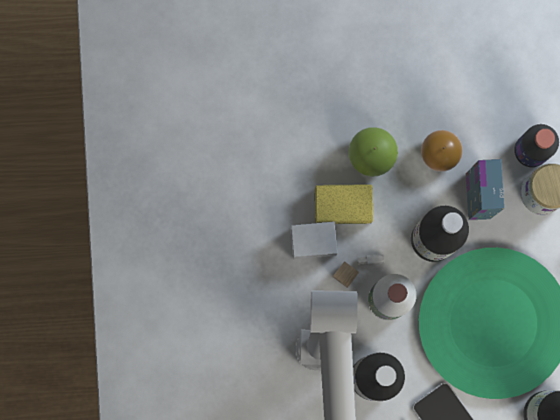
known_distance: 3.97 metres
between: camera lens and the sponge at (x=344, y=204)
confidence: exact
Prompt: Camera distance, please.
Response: From what you told me, 3.97 metres.

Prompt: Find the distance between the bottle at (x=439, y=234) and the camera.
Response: 3.71 metres.

